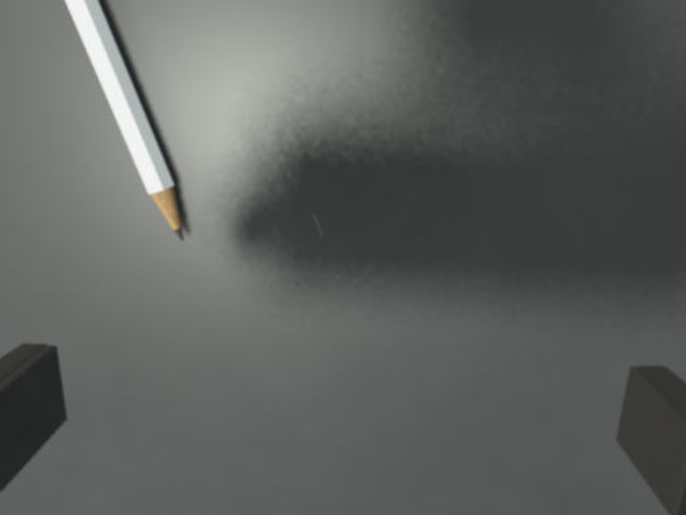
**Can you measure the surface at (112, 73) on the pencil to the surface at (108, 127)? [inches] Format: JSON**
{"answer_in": 0.8}

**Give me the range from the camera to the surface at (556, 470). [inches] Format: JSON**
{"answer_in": 8}

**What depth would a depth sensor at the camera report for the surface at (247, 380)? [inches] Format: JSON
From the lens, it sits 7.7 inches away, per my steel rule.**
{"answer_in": 7.7}

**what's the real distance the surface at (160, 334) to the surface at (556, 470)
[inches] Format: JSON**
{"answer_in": 6.1}

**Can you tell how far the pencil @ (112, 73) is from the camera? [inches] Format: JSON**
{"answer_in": 6.1}

